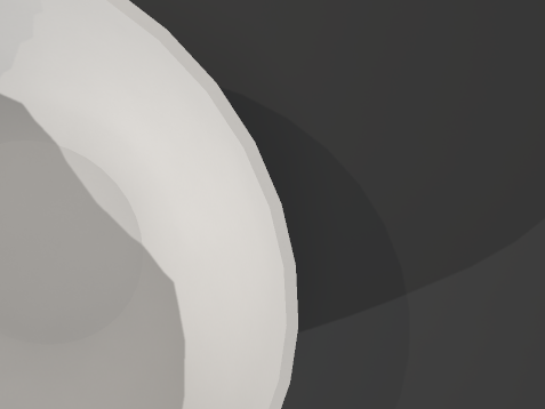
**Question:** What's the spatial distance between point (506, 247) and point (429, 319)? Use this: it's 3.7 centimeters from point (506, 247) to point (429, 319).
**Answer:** 3.7 centimeters

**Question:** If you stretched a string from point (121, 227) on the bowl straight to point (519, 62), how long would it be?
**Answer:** 14.2 centimeters

